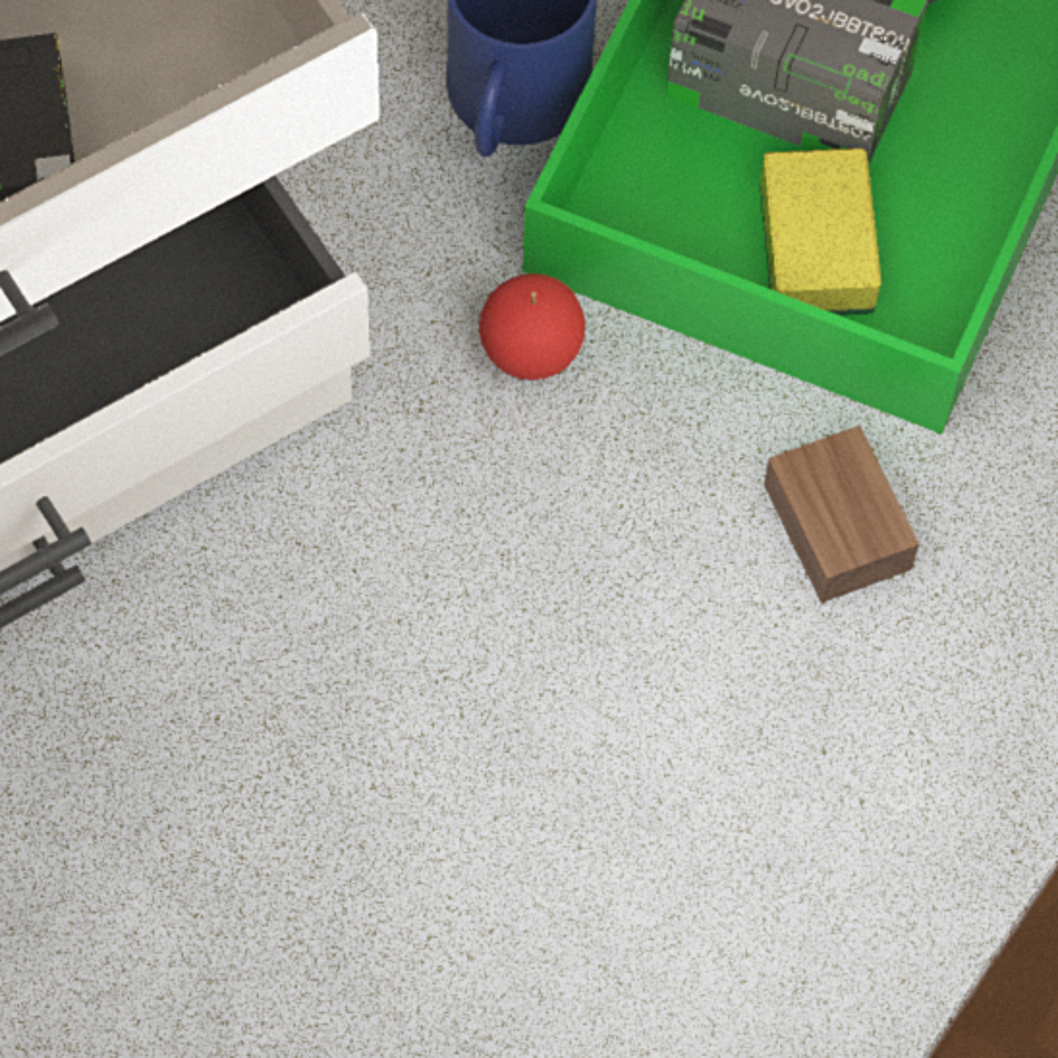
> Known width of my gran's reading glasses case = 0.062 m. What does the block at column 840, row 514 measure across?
0.06 m
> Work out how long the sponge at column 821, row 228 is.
0.1 m
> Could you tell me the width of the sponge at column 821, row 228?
0.06 m
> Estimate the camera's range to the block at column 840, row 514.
2 m
